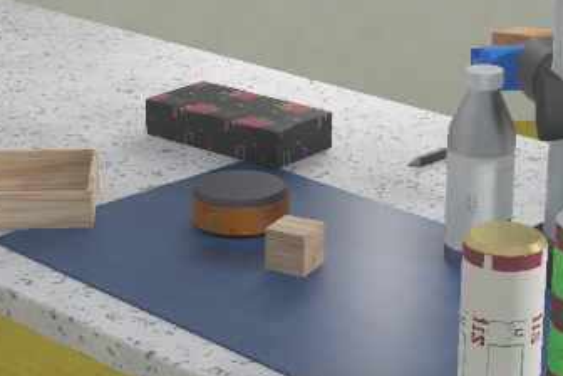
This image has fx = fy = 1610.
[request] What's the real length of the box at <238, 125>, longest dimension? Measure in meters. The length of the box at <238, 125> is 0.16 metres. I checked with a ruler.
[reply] 0.16
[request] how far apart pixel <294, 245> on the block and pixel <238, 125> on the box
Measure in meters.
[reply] 0.24
